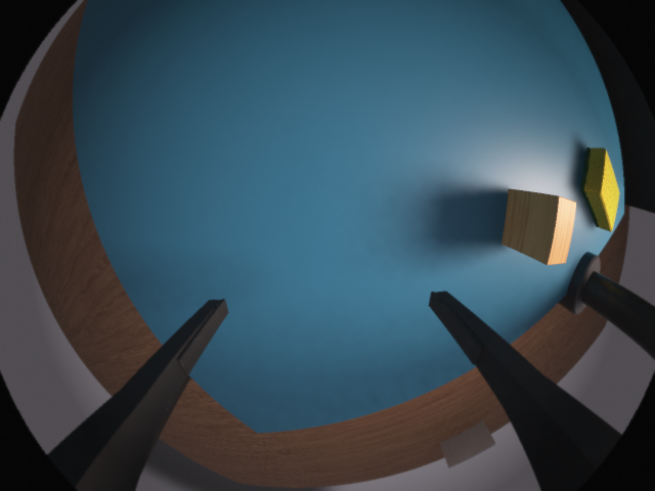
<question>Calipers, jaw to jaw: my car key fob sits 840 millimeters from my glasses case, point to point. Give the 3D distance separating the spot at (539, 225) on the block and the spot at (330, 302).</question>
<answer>approximately 156 millimeters</answer>
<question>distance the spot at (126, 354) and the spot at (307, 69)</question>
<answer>approximately 2473 millimeters</answer>
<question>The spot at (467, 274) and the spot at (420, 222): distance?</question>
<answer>approximately 61 millimeters</answer>
